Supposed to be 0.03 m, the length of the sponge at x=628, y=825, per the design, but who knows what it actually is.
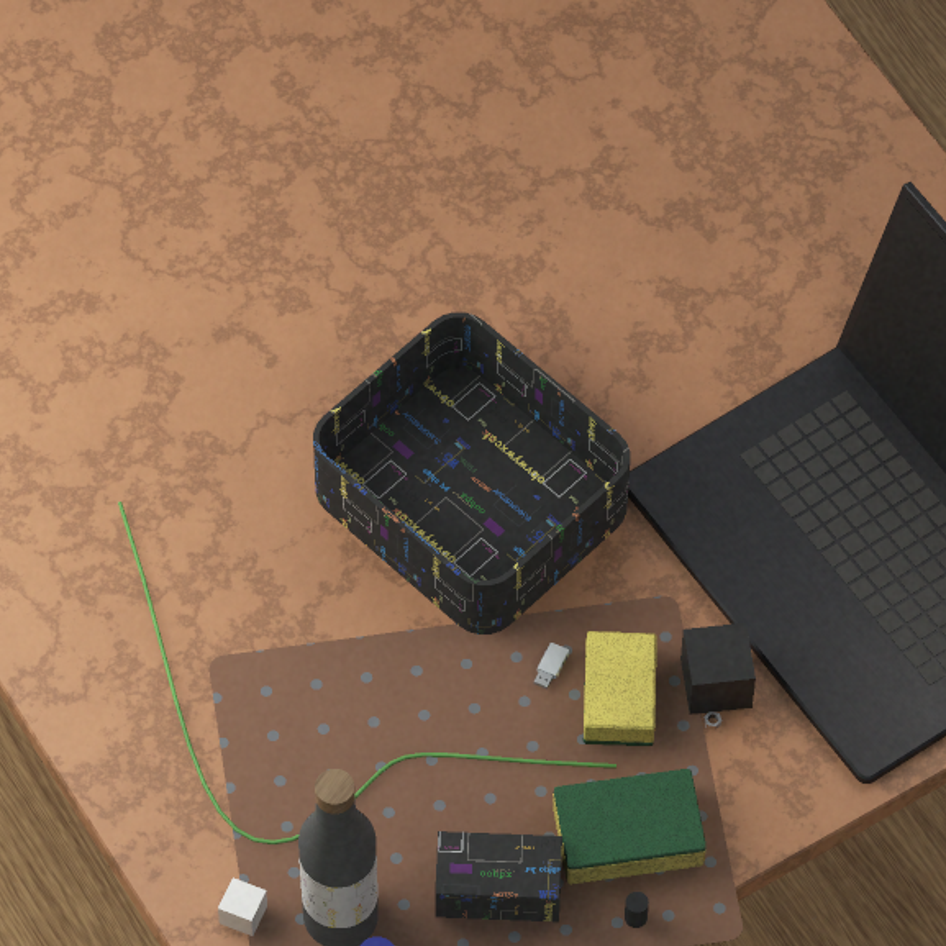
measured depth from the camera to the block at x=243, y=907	3.81 m
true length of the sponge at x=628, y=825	0.11 m
